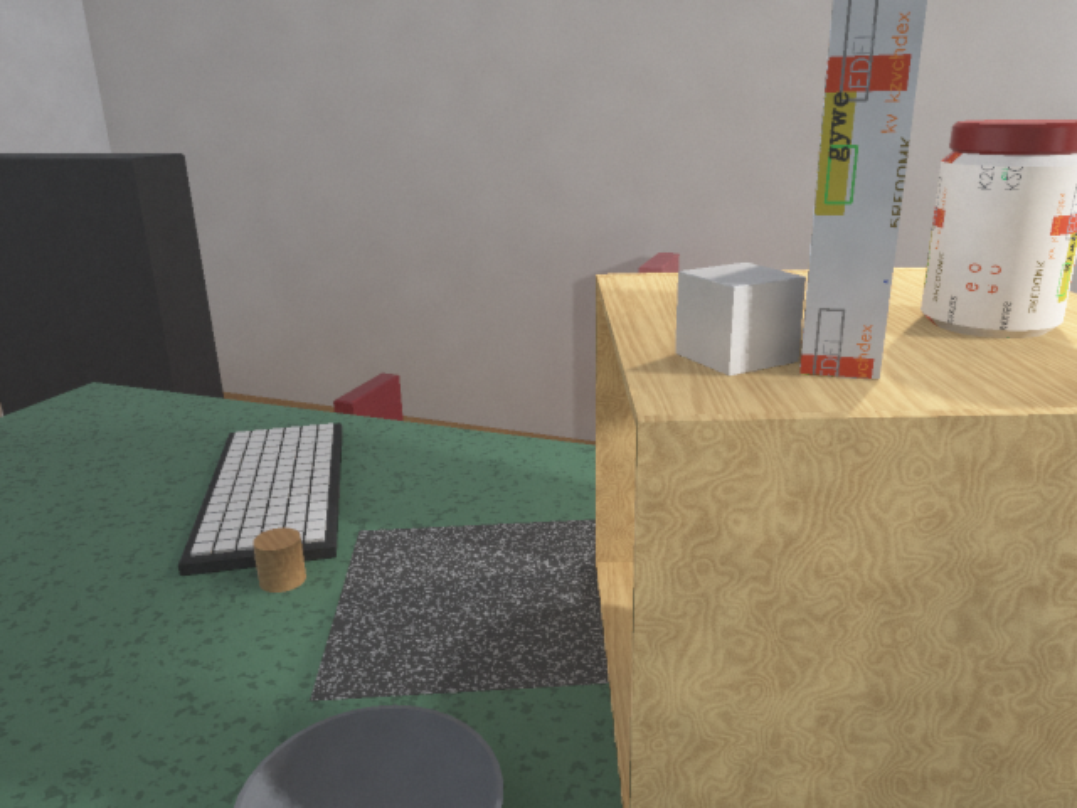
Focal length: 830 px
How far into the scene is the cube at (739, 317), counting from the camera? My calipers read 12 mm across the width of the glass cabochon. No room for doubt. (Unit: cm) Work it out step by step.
True size ≈ 6.1 cm
Edges: (676, 316), (802, 321)
Size in pixels = √((802 - 676)² + (321 - 316)²) = 126 px
Distance from the camera = focal length · true size / size in pixels = 830 · 6.1 / 126 = 40.2 cm
